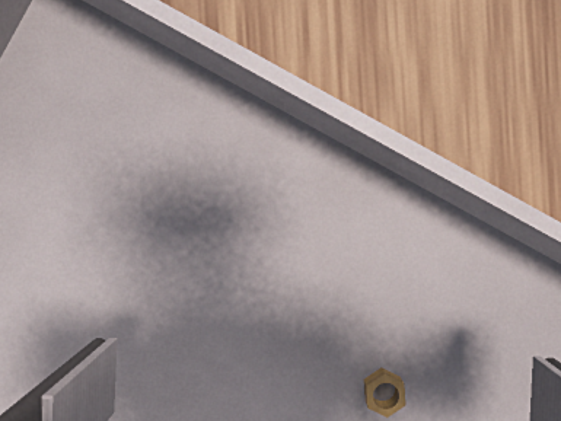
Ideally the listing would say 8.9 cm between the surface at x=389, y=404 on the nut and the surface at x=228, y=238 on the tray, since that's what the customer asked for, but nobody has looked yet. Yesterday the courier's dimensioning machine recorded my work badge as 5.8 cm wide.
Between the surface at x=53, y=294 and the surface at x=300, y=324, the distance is 8.6 cm.
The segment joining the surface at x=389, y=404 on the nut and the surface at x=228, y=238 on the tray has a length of 7.9 cm.
